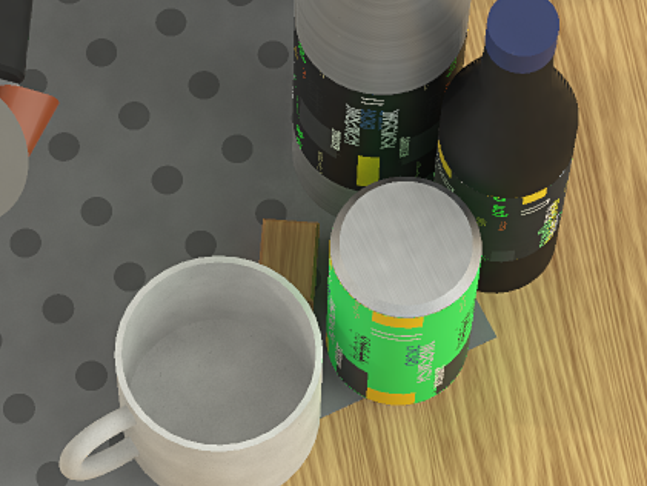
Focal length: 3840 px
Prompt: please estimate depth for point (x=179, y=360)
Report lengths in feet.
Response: 5.8 ft

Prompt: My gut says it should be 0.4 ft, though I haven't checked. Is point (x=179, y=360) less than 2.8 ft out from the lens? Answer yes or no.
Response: no

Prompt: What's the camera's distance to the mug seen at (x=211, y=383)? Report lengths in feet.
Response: 5.8 ft

